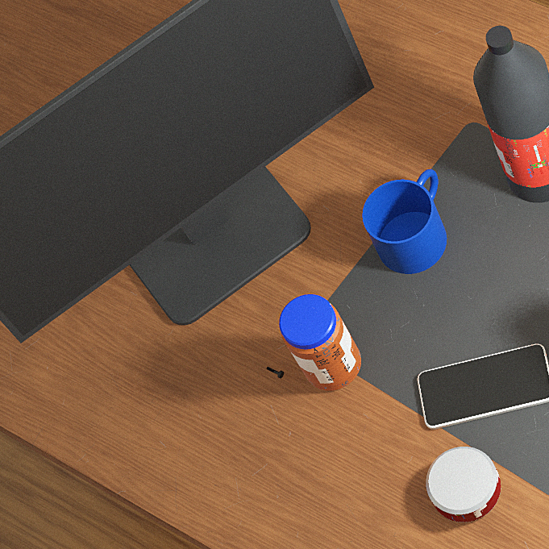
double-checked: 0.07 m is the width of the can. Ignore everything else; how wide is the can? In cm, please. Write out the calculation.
Actual size ≈ 7.0 cm (as stated)
So the width is 7.0 cm.
